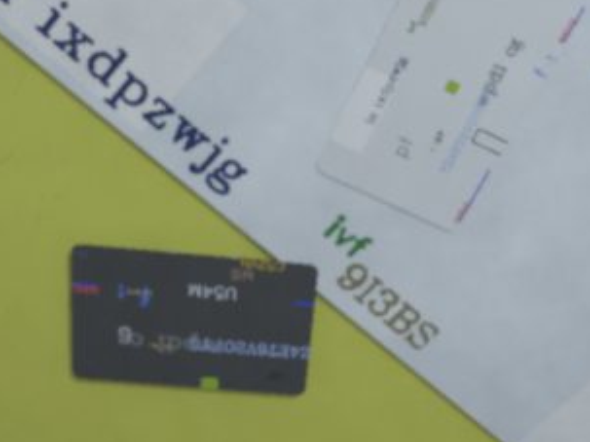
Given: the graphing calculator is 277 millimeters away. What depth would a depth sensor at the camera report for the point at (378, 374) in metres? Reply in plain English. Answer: About 0.294 meters.
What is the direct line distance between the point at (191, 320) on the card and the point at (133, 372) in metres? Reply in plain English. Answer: About 0.031 meters apart.
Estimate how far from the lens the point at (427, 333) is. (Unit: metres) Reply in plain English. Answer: It's 0.284 meters away.
